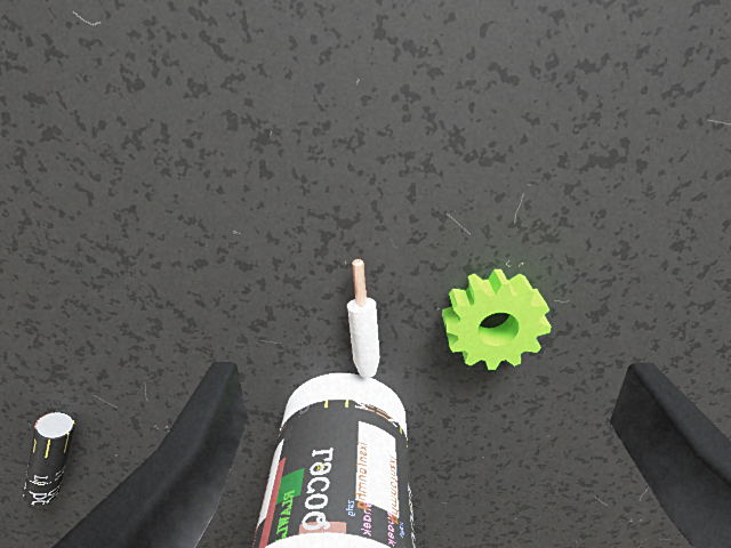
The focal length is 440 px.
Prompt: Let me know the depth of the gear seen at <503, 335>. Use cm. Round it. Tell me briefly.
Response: Somewhere near 17 cm.

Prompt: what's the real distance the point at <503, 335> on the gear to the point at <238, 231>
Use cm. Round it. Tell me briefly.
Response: Roughly 10 cm.

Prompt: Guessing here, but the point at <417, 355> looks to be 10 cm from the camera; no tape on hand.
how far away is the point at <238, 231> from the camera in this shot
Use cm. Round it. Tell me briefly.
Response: Roughly 15 cm from the viewpoint.

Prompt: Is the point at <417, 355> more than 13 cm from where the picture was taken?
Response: yes

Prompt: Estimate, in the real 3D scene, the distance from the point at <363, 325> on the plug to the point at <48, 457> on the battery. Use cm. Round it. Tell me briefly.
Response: approx 15 cm

